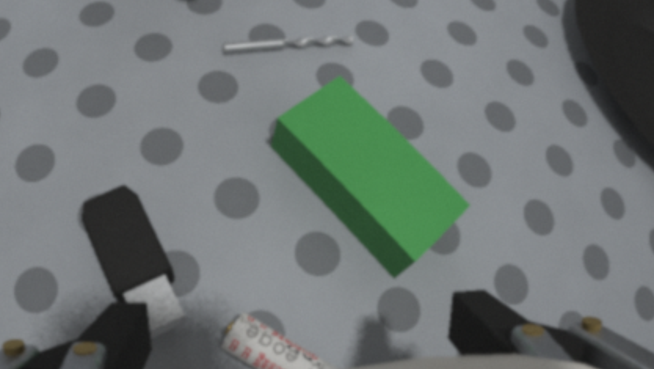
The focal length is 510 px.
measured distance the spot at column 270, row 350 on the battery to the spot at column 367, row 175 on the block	0.069 m
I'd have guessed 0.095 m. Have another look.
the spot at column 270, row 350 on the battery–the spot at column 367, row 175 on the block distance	0.069 m
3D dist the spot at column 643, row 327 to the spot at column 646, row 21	0.223 m
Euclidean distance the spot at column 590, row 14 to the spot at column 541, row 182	0.133 m
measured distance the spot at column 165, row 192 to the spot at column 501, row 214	0.139 m
